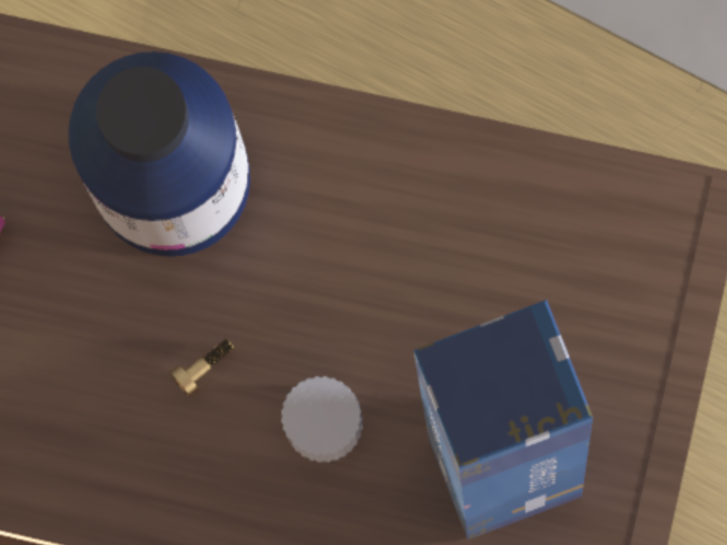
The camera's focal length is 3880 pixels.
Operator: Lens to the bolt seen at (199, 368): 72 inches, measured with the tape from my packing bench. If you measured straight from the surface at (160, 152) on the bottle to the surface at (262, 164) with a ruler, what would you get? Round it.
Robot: I get 6 inches.
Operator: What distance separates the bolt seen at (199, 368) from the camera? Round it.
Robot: That's 72 inches.
